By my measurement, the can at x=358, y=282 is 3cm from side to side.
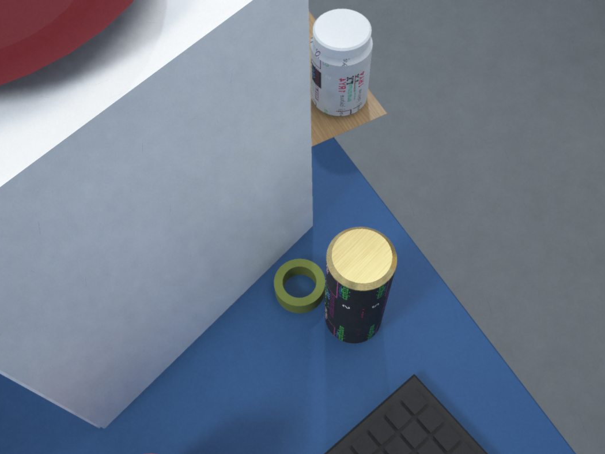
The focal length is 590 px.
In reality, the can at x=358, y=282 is 3cm wide.
